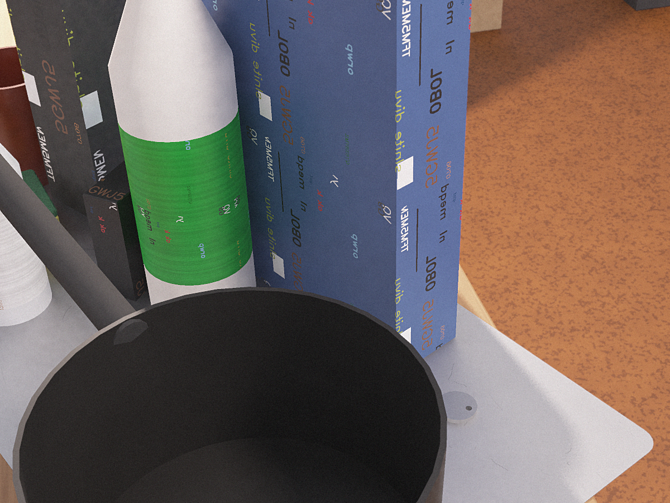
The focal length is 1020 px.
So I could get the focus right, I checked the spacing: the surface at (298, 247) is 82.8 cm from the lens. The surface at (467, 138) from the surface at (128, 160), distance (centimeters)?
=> I get 225.7 cm.
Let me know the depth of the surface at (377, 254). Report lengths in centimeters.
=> That's 74.4 cm.
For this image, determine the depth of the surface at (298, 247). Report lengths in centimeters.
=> No need to estimate: it's 82.8 cm.
